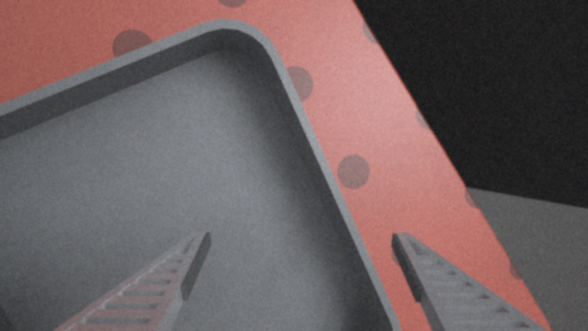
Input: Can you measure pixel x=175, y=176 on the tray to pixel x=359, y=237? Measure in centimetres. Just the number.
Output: 9.4
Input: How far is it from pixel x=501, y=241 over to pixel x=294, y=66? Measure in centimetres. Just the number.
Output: 108.4
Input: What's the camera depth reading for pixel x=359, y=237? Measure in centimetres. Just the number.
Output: 15.9
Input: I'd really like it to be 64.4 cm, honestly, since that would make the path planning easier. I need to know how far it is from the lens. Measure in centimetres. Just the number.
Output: 15.9
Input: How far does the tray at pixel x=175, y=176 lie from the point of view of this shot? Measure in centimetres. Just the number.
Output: 17.3
